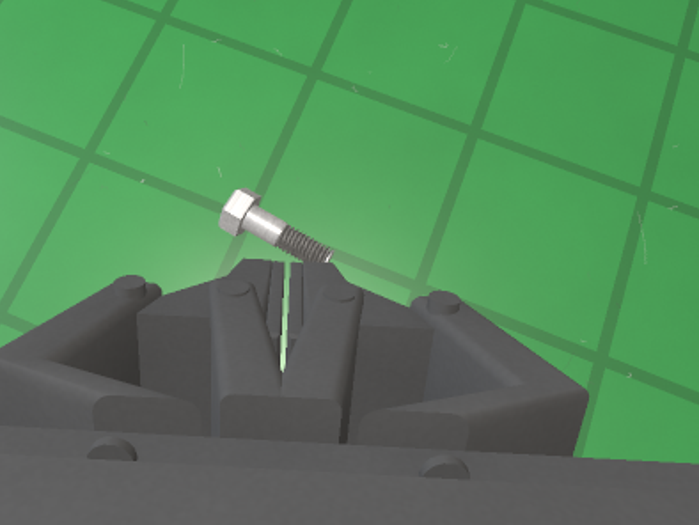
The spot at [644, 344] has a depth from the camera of 18 cm.
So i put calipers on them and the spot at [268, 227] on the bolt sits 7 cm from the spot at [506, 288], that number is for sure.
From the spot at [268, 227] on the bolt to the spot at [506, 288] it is 7 cm.
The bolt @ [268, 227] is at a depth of 17 cm.
